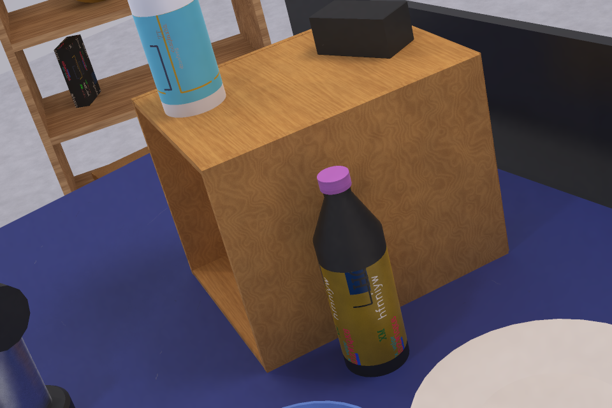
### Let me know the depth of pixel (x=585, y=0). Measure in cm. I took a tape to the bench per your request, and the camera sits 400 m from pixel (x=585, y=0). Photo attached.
It looks closer to 404.3 centimeters, so I'd double-check that 400 m.

